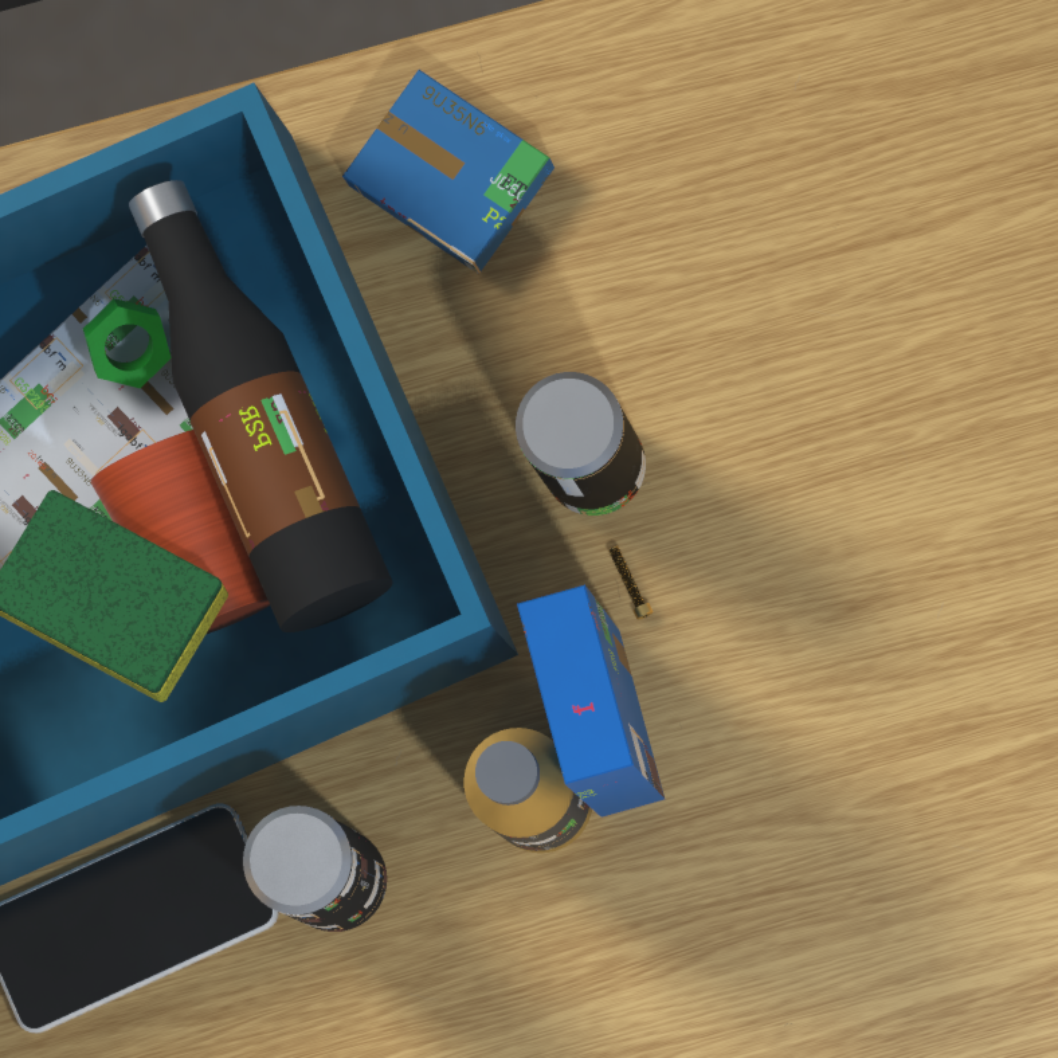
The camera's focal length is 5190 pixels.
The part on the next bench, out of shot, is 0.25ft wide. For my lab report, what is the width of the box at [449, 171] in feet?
0.3ft.
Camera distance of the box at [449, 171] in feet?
8.8ft.
